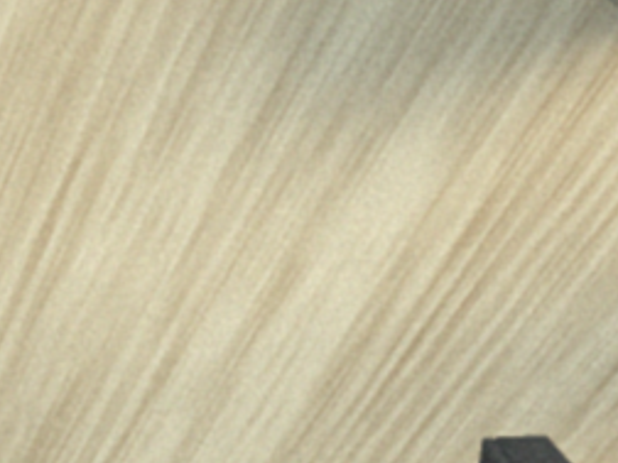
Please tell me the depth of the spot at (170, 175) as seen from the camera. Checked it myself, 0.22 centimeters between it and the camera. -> It looks closer to 25 centimeters, so I'd double-check that 0.22 centimeters.
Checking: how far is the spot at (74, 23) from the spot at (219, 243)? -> roughly 9 centimeters
